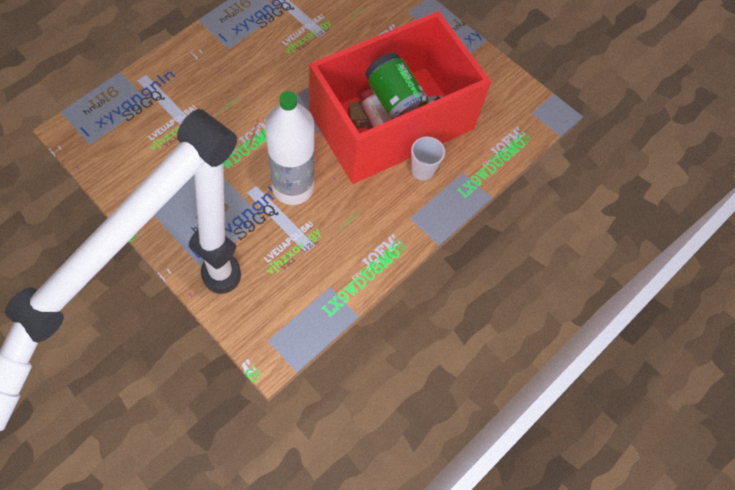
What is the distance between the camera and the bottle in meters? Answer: approximately 1.28m
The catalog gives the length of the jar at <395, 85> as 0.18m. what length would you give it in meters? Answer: 0.18m
